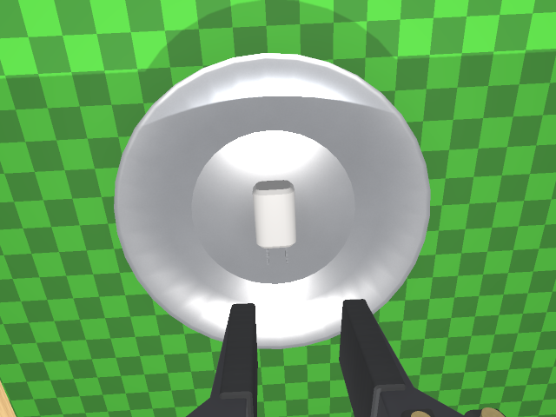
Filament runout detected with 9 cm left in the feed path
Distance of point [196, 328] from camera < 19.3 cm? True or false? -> False
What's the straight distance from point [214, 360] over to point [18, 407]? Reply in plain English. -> The straight-line distance between point [214, 360] and point [18, 407] is 17.3 cm.
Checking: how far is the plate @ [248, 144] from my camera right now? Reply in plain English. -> The plate @ [248, 144] sits 20.6 cm from the camera.
